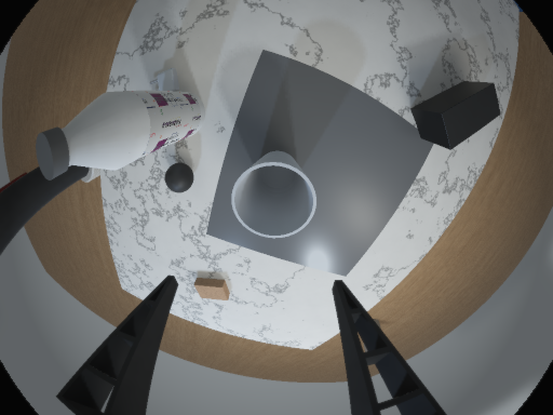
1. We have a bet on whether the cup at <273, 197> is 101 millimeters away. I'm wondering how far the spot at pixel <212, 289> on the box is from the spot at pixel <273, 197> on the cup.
251 millimeters
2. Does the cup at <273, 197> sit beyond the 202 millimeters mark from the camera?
Yes
